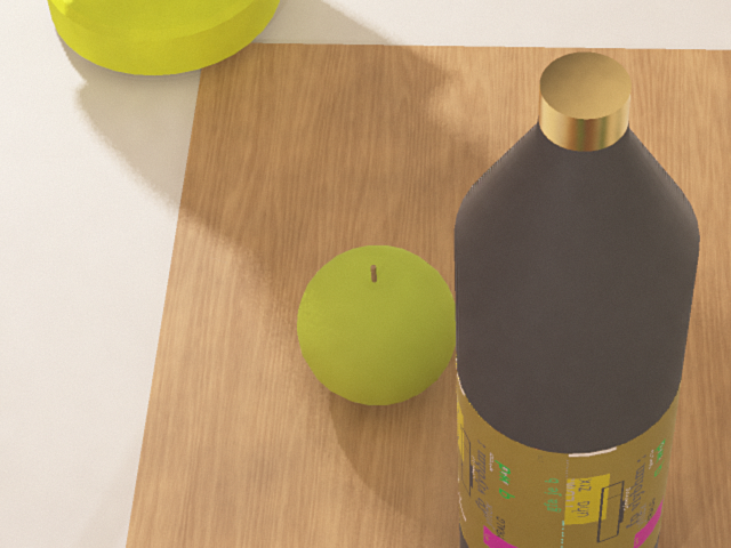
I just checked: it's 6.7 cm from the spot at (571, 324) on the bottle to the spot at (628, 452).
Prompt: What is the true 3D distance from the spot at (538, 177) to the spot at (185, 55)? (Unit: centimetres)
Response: 32.3

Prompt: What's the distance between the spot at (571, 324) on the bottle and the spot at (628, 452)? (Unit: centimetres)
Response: 6.7

